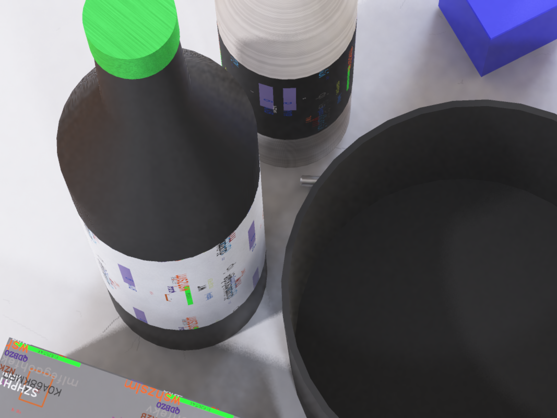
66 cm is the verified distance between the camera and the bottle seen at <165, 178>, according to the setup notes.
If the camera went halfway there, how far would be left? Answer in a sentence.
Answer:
Going by the figure you gave, it's 33 cm.
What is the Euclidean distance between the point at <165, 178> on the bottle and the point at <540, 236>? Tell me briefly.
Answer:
Straight line: 26.9 cm.
